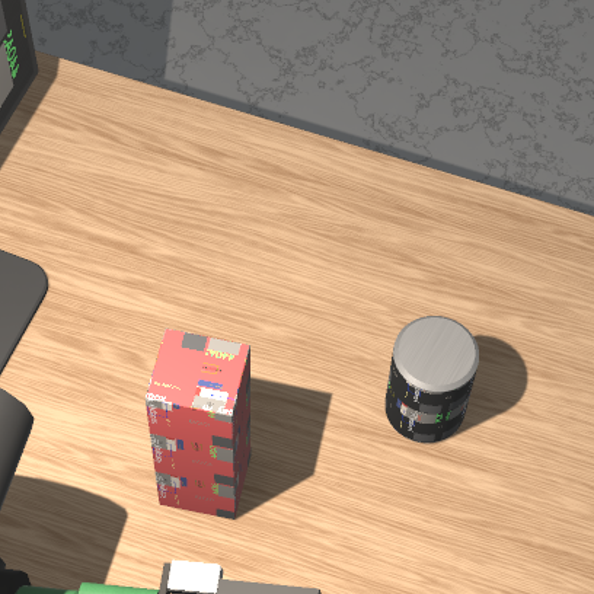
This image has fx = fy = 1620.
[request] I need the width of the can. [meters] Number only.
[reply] 0.07
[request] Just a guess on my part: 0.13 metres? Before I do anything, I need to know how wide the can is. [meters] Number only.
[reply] 0.07
